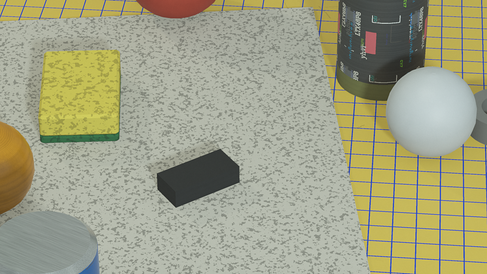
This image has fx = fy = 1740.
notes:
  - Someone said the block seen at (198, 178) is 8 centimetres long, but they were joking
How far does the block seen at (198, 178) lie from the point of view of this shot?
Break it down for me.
True span ≈ 5.8 cm
Edges: (160, 192), (235, 163)
Span in the image = √((235 − 160)² + (192 − 163)²) = 80 px
Distance from the camera = focal length × true span ÷ span in the image = 1740 × 5.8 ÷ 80 = 126.2 cm
